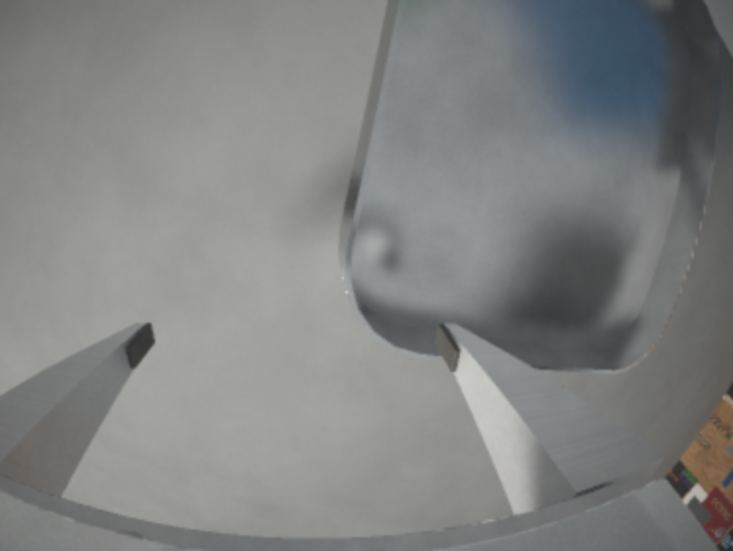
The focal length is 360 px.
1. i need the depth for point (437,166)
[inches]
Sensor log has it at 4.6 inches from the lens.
That's 4.6 inches.
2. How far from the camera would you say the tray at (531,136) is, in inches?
Depth: 4.7 inches.
